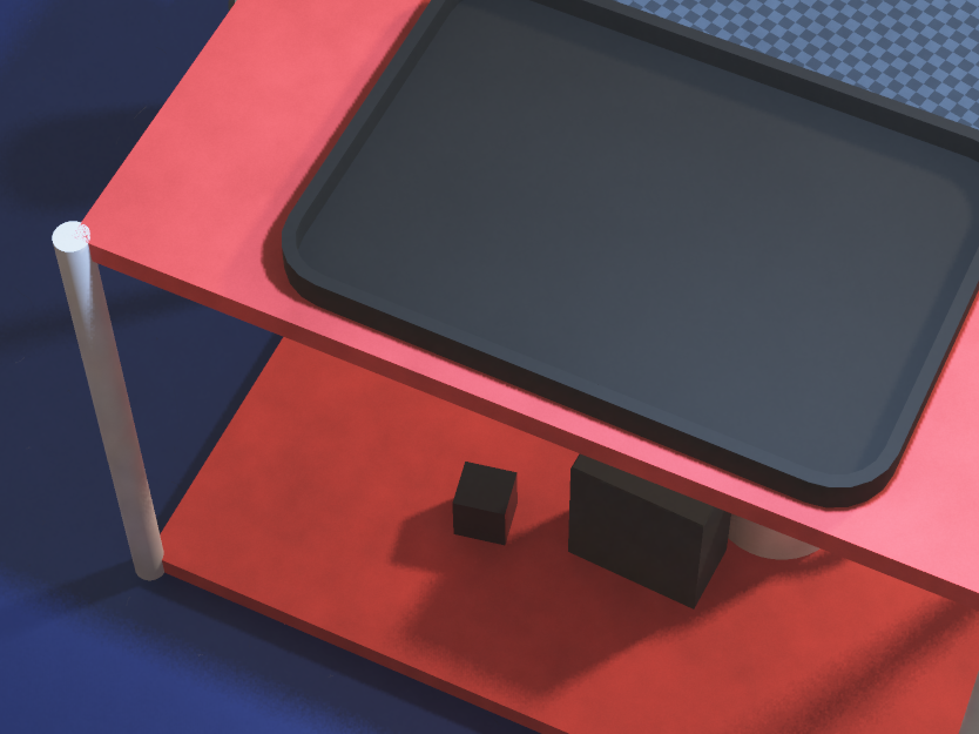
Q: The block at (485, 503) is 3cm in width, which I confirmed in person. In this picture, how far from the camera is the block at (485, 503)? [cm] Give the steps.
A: Real size = 3.0 cm (given)
Edge pixels: (455, 496), (514, 509)
Apparent size = √((514 - 455)² + (509 - 496)²) = 60 px
Focal length ≈ 2560 px
Depth = focal length × real size / apparent size = 2560 × 3.0 / 60 = 128.0 cm
